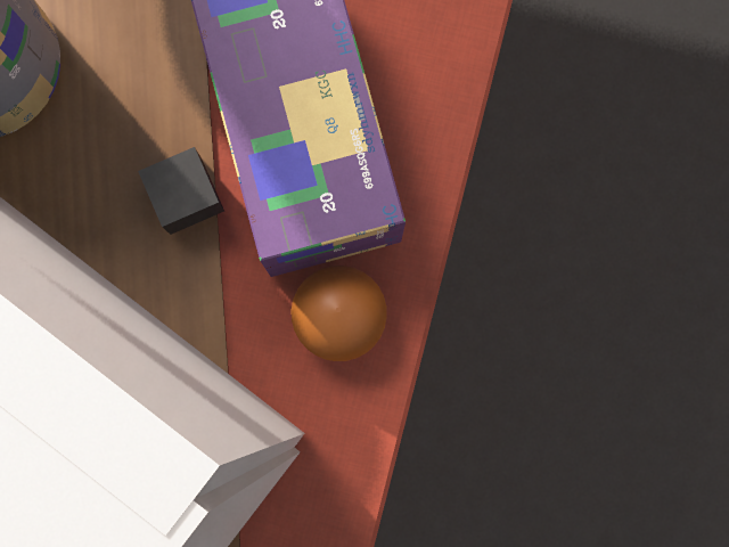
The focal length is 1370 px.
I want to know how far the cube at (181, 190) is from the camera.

In camera coordinates, the cube at (181, 190) has a depth of 61 centimeters.

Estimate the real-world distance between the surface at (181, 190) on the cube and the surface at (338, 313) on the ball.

The surface at (181, 190) on the cube and the surface at (338, 313) on the ball are 9 centimeters apart.

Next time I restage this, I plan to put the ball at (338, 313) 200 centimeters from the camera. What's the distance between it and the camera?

The distance between the lens and the ball at (338, 313) is 59 centimeters.

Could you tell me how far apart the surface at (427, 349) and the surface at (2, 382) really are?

As the crow flies, the surface at (427, 349) to the surface at (2, 382) is 127 centimeters.

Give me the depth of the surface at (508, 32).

The distance between the lens and the surface at (508, 32) is 155 centimeters.

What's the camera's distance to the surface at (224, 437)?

The camera is separated from the surface at (224, 437) by 31 centimeters.

